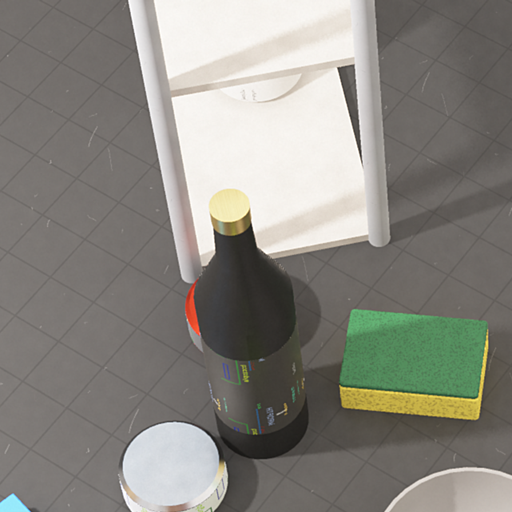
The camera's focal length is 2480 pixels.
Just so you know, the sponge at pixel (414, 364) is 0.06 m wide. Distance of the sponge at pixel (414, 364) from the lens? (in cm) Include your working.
Actual size = 6.0 cm (given)
Edge pixels: (409, 412), (418, 315)
Apparent size = sqrt((418 - 409)**2 + (412 - 315)**2) = 97 px
Distance = focal length * actual size / apparent size = 2480 * 6.0 / 97 = 153.4 cm
